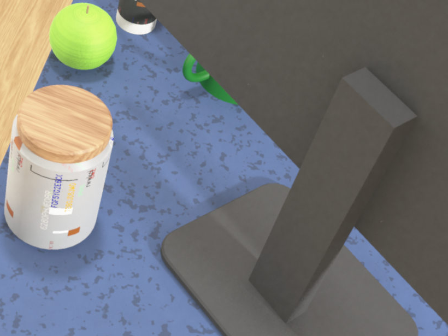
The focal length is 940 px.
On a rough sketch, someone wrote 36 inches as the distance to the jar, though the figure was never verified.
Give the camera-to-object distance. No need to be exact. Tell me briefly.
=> Around 31 inches.
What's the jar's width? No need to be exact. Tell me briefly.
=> The jar: about 3 inches.
